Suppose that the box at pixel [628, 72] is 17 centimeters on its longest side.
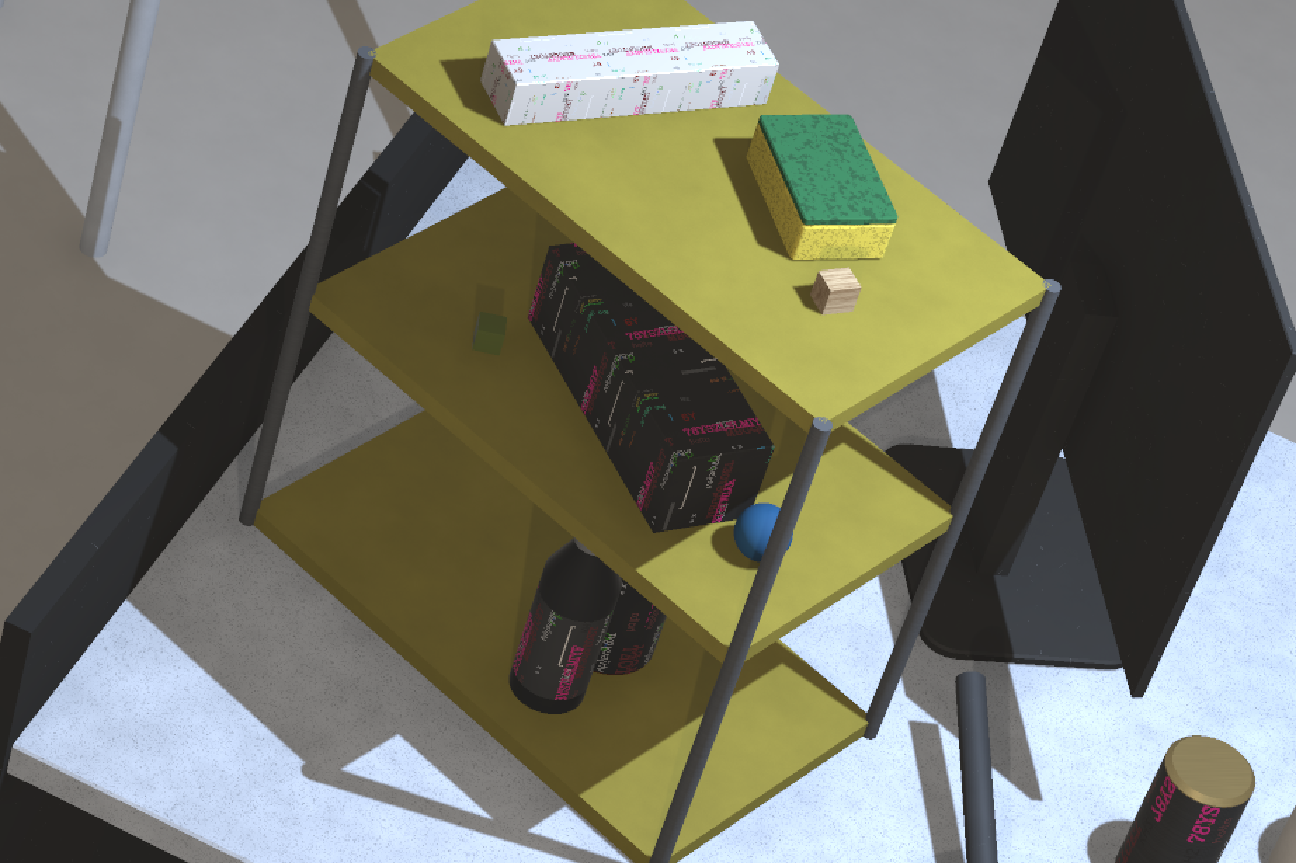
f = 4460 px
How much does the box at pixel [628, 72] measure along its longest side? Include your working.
Real size: about 17.0 cm, as given
There's nothing to calculate: the length is 17.0 cm.
